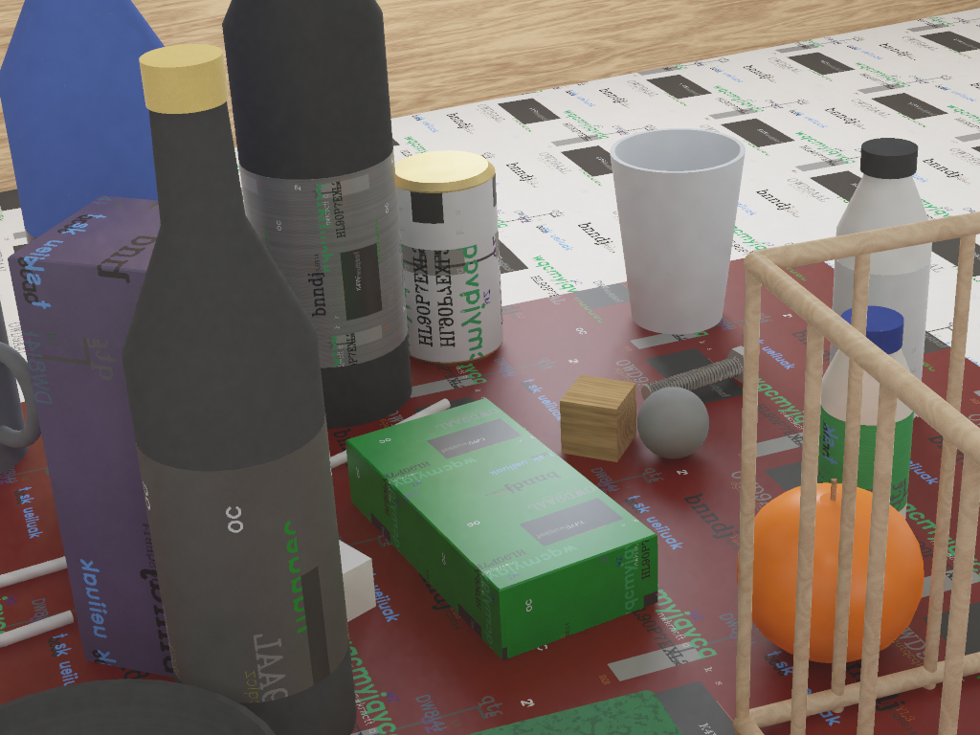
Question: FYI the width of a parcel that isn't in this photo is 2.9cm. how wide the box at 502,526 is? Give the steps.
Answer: Depth ~ 82.4 cm
Endpoints: (432, 587), (564, 461)
Span in the image = sqrt((564 - 432)**2 + (587 - 461)**2) = 182 px
Focal length ~ 1650 px
True span = depth * span in the image / focal length = 82.4 * 182 / 1650 = 9.1 cm
